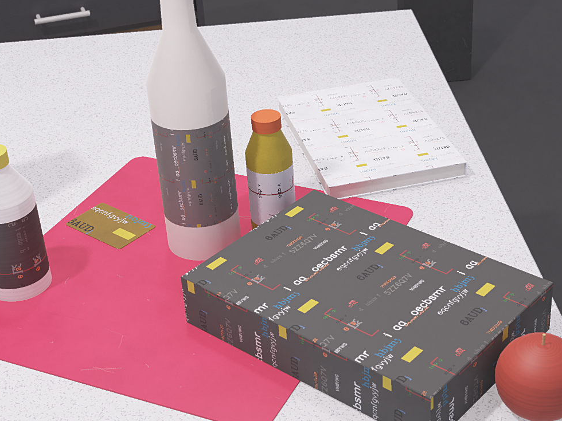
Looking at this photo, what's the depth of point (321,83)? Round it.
147 cm
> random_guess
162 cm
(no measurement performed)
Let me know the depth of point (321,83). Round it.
147 cm
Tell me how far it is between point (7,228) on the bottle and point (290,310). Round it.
29 cm
